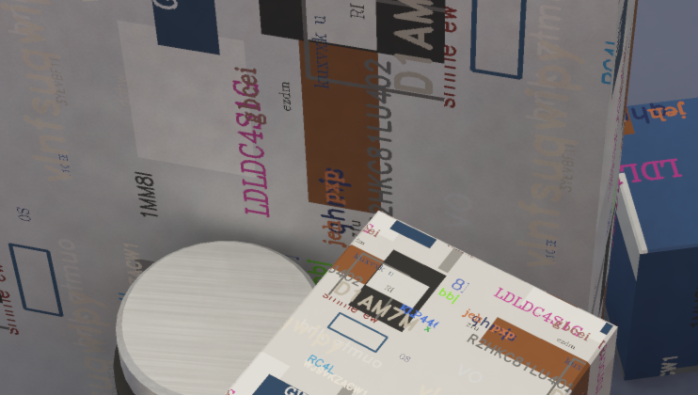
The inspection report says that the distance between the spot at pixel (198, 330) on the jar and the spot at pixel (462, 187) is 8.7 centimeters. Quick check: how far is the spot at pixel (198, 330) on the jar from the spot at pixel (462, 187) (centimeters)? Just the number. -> 8.7
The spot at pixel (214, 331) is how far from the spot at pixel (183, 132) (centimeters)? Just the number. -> 5.8
